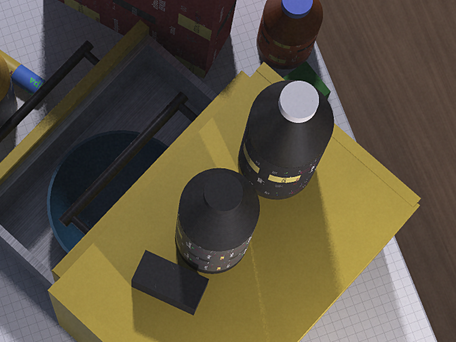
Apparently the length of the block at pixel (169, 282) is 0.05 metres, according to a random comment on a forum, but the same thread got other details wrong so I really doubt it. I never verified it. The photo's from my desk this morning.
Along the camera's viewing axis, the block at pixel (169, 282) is 1.35 metres out.
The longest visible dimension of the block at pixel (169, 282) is 0.06 metres.
